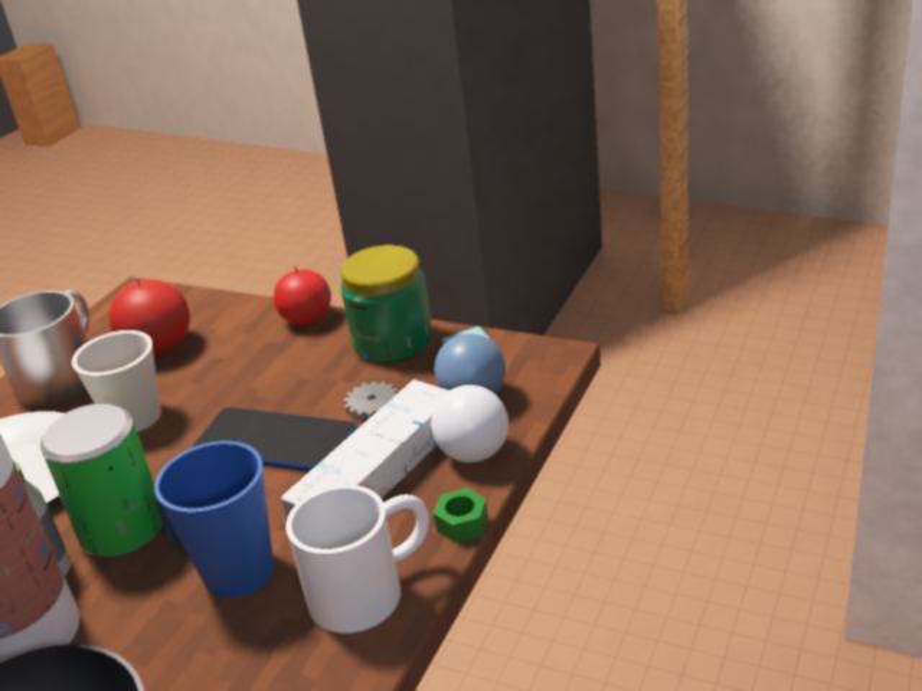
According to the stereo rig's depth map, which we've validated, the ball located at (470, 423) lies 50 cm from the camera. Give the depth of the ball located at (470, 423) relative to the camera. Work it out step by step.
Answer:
Depth = 50.0 cm (as stated)
There's nothing to calculate: the depth is 50.0 cm.
